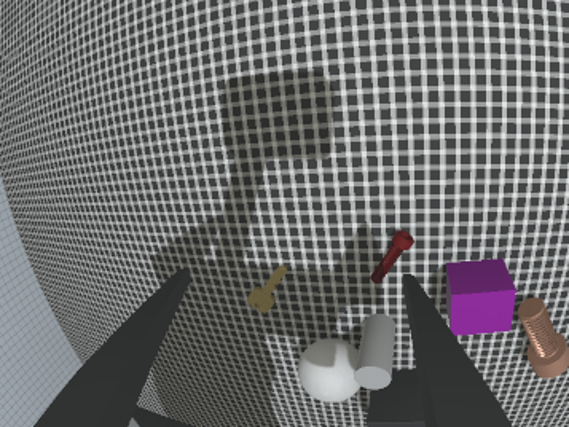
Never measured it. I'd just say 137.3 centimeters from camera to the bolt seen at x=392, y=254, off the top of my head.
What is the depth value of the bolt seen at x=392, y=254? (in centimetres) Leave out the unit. 19.4
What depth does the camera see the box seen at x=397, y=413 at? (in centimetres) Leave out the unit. 20.3
